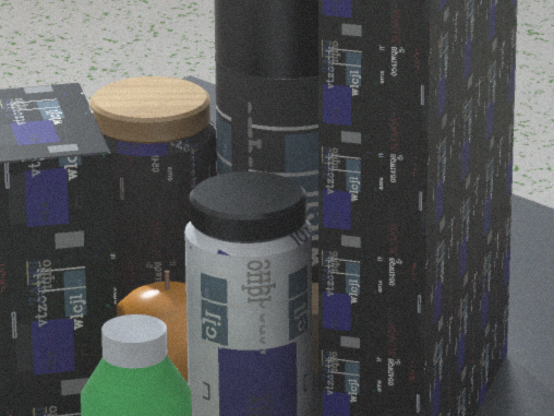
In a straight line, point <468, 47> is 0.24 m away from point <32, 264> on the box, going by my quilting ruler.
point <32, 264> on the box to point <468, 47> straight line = 0.24 m
